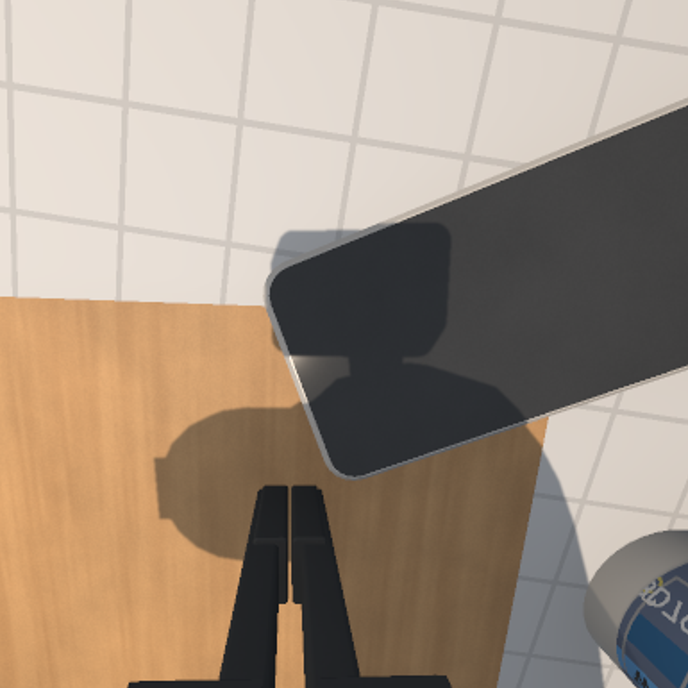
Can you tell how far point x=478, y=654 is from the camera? Roughly 12.6 centimeters from the viewpoint.
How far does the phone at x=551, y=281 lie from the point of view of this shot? The camera is 11.4 centimeters from the phone at x=551, y=281.
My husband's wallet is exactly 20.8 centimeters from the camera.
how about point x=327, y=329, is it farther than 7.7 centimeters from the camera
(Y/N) Y
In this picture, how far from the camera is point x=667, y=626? 10.6 centimeters from the camera.
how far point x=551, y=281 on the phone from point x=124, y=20 It comes to 13.8 centimeters.
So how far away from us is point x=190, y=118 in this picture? 11.1 centimeters, roughly.
